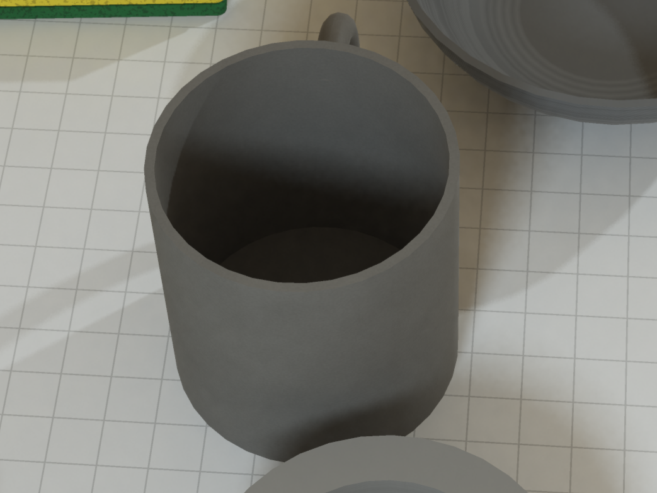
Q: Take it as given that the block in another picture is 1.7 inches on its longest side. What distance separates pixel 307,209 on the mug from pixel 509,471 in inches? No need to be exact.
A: 4 inches
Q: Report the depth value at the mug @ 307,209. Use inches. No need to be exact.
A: 30 inches
